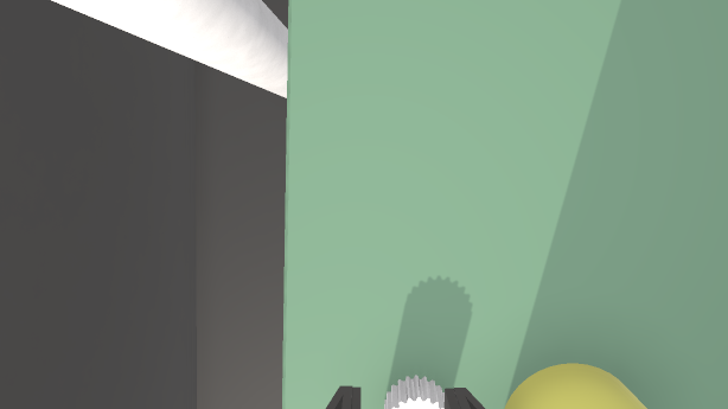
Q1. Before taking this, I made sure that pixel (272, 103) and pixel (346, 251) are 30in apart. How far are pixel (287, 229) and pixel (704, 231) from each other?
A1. approximately 7.1in

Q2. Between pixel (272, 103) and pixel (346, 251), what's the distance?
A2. 30in

